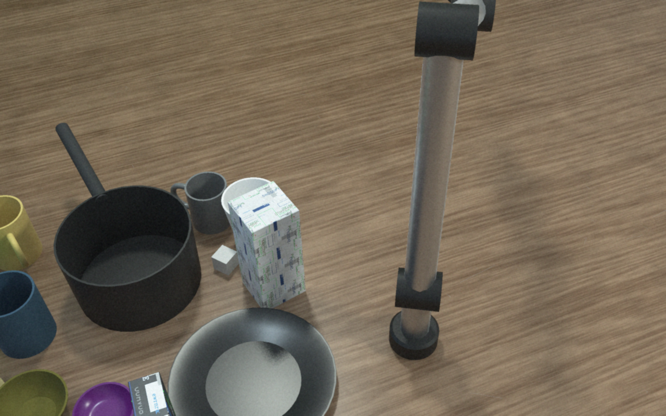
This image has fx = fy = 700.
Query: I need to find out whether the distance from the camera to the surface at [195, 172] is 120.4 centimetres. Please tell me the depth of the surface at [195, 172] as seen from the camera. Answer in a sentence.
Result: I'd estimate 129 centimetres.
